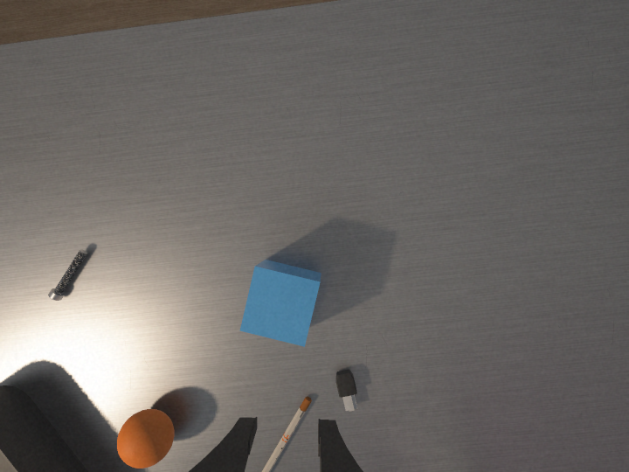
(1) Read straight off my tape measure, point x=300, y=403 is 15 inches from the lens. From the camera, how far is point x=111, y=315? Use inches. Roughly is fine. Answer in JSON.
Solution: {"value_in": 15}
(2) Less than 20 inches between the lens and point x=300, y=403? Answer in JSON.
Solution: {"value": true}
